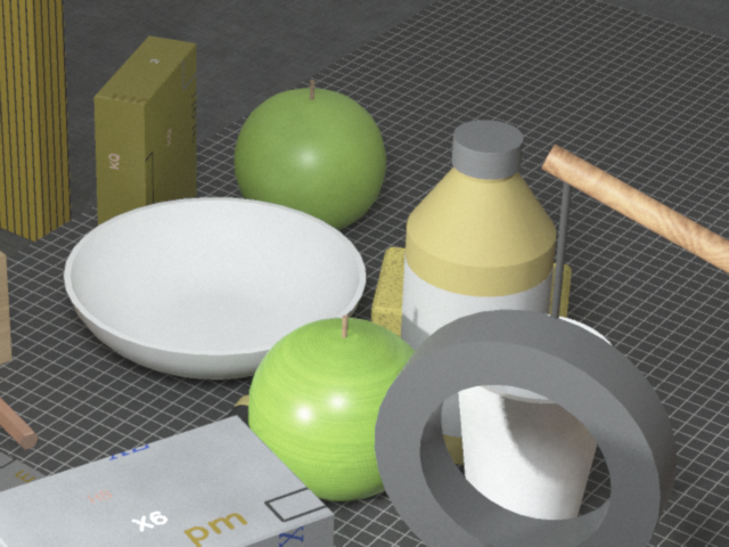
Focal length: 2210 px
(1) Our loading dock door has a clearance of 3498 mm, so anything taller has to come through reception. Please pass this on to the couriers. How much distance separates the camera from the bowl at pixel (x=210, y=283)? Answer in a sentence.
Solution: The camera is separated from the bowl at pixel (x=210, y=283) by 1115 mm.
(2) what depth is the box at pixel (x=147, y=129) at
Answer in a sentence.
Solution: The depth of the box at pixel (x=147, y=129) is 1103 mm.
